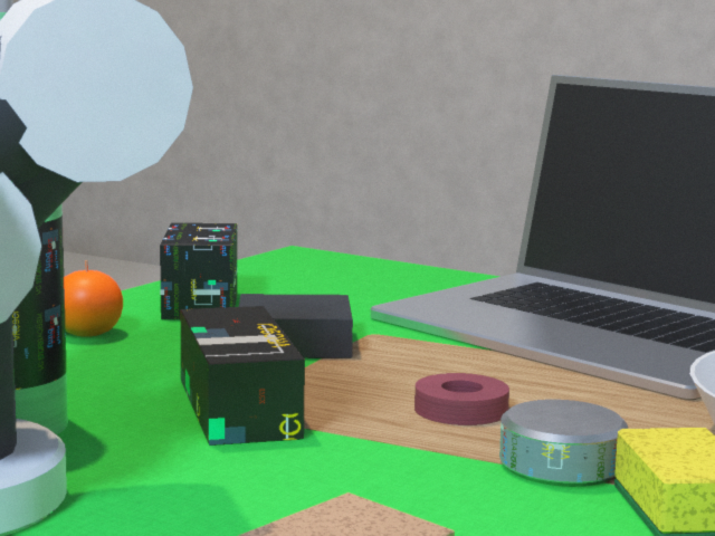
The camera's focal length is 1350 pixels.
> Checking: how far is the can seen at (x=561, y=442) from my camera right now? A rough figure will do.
34 inches from the camera.
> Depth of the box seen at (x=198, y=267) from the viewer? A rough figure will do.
Roughly 50 inches from the viewpoint.
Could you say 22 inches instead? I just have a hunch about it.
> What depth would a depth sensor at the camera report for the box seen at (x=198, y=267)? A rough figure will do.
Estimated at 50 inches.
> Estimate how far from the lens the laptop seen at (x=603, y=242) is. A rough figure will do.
55 inches from the camera.
